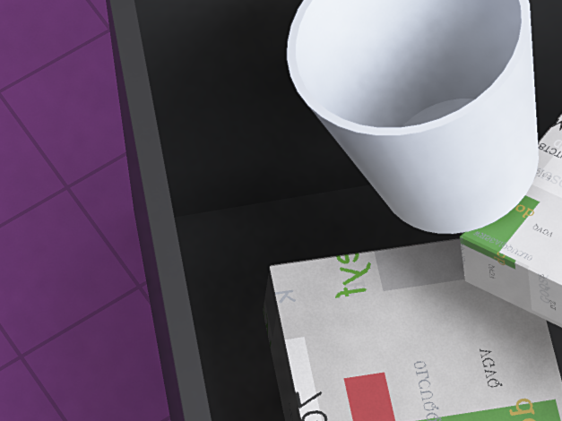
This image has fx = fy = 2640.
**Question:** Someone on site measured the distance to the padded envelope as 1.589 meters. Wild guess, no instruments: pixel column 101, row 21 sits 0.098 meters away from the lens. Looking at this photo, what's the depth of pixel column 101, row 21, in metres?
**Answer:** about 1.157 meters

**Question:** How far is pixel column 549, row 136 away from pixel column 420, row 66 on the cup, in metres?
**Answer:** about 0.054 meters

